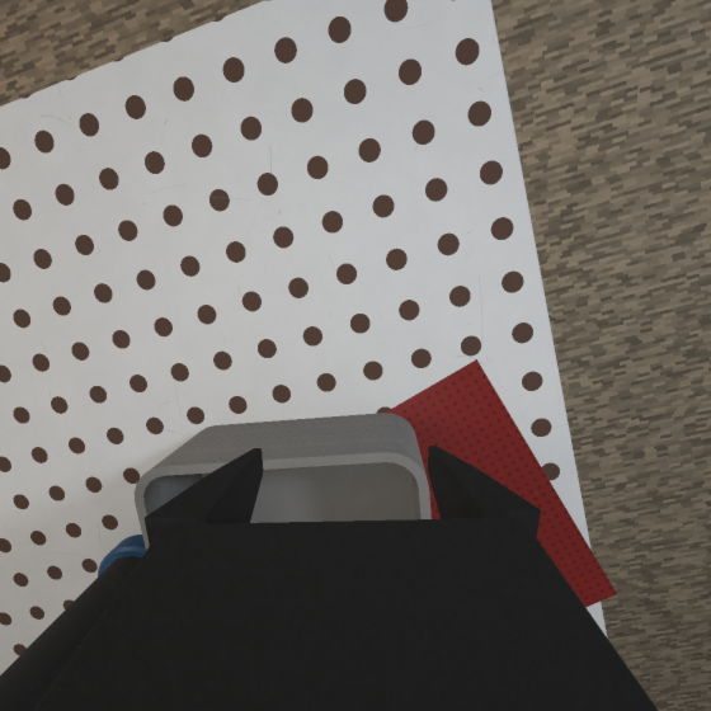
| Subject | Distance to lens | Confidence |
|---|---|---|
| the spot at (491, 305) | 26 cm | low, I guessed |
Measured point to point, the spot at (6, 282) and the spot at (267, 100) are 30 cm apart.
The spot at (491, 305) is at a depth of 29 cm.
